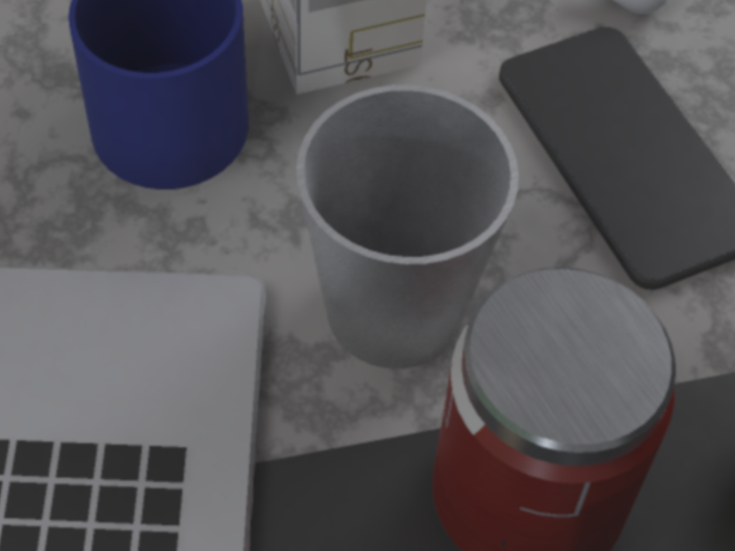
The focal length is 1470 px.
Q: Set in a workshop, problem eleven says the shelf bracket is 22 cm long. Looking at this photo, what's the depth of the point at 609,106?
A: around 73.8 cm
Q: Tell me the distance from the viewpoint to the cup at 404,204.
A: around 66.5 cm
